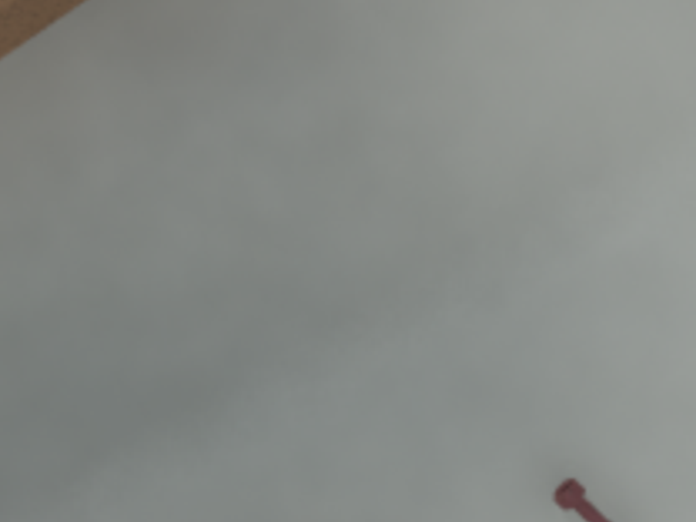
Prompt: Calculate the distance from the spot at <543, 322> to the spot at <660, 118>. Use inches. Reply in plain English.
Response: Straight-line distance, the spot at <543, 322> to the spot at <660, 118>: 1.5 inches.

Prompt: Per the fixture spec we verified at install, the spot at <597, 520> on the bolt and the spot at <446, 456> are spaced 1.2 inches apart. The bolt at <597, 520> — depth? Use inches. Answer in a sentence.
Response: In camera coordinates, the bolt at <597, 520> has a depth of 6.7 inches.

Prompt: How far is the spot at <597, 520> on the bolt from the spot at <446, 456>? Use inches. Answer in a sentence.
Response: In the real scene, the spot at <597, 520> on the bolt and the spot at <446, 456> are separated by 1.2 inches, point to point.

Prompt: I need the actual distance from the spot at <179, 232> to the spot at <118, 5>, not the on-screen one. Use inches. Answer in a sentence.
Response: The vector from the spot at <179, 232> to the spot at <118, 5> has a length of 1.4 inches.

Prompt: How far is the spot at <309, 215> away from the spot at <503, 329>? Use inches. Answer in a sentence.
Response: The distance from the spot at <309, 215> to the spot at <503, 329> is 1.5 inches.

